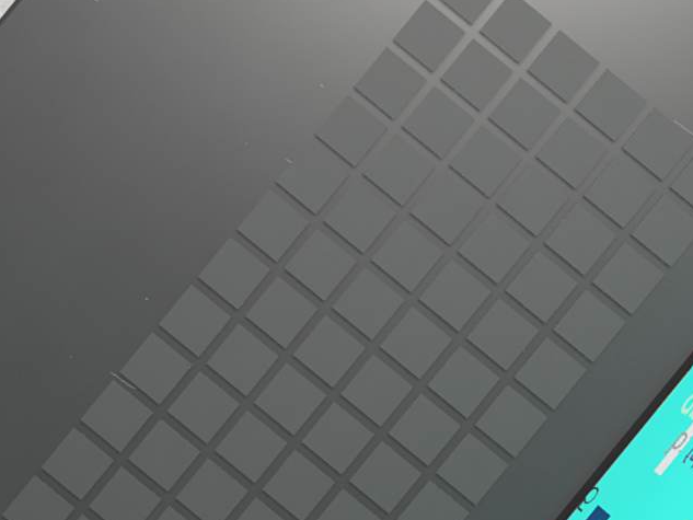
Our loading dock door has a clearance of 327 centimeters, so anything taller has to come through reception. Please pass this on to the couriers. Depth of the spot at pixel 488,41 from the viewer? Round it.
roughly 61 centimeters
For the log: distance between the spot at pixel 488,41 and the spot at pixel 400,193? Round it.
roughly 5 centimeters
